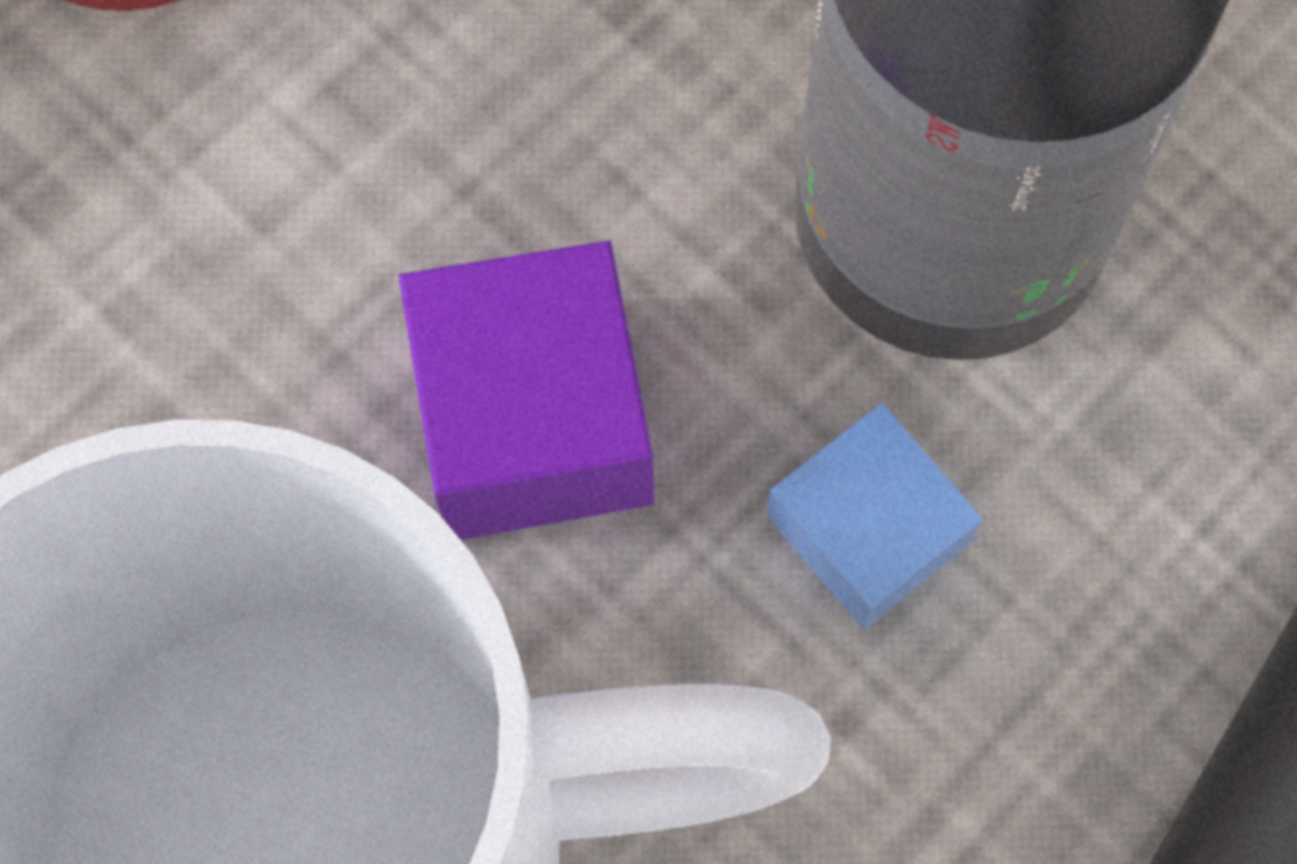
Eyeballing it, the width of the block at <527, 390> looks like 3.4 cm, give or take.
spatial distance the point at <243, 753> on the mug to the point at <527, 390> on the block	6.6 cm
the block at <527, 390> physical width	3.1 cm
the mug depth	34.3 cm
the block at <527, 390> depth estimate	34.2 cm
